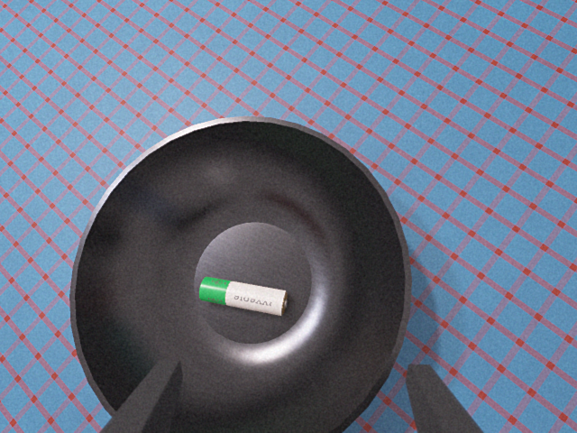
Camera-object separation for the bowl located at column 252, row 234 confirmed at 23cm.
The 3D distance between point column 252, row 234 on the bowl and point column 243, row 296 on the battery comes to 4.1cm.
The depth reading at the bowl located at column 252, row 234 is 23cm.
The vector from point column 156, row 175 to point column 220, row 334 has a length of 10cm.
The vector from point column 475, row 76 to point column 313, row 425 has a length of 23cm.
